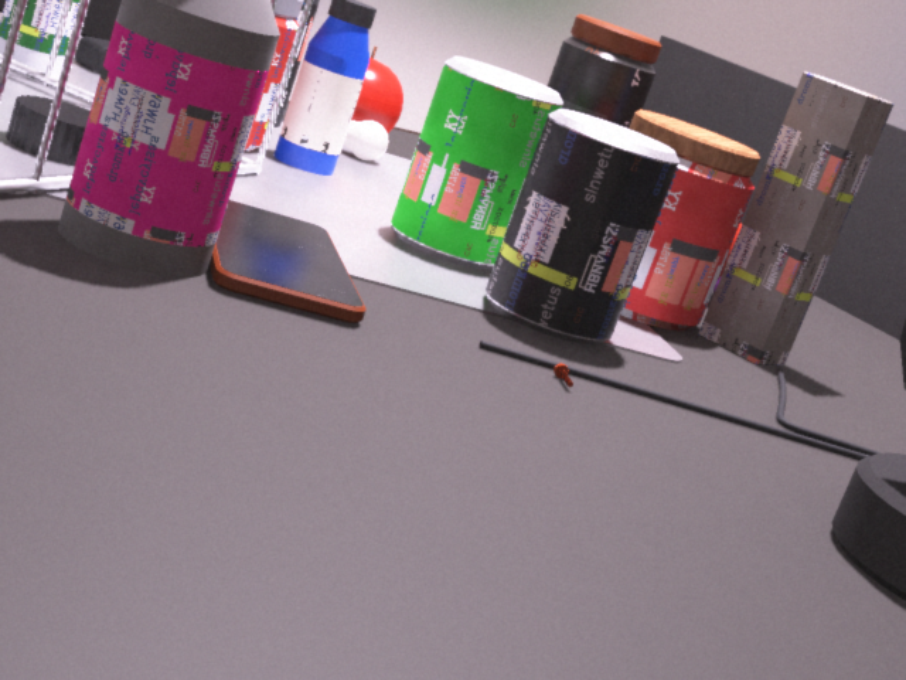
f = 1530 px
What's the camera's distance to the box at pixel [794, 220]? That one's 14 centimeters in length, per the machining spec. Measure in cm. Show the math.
Real size ≈ 14.0 cm (given)
Edge pixels: (740, 355), (849, 86)
Size in the image = sqrt((849 - 740)^2 + (355 - 86)^2) = 290 px
Depth = focal length * real size / size in the image = 1530 * 14.0 / 290 = 73.9 cm
